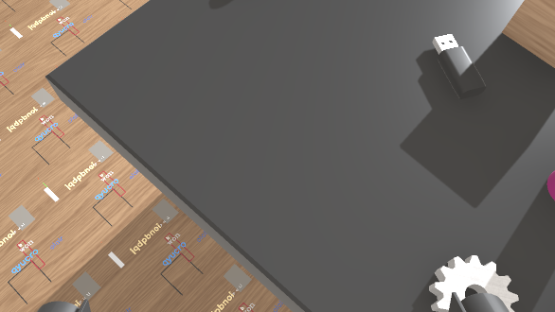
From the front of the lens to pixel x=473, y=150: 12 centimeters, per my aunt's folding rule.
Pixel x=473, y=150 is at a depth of 12 centimeters.
